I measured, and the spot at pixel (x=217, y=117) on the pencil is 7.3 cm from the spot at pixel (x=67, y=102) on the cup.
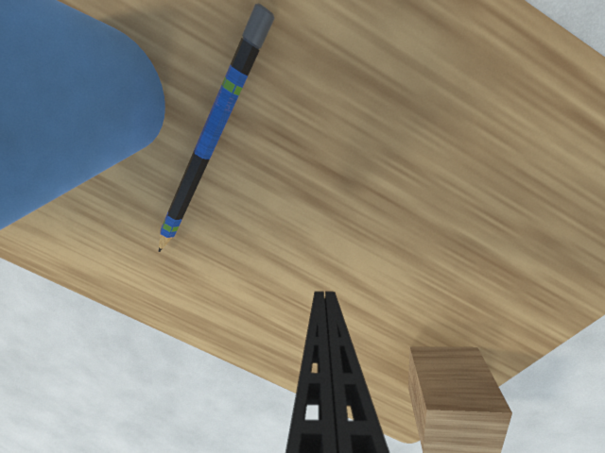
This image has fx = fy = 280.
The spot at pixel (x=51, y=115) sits 9.2 cm from the camera.
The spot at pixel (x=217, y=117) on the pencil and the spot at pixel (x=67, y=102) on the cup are 7.3 cm apart.
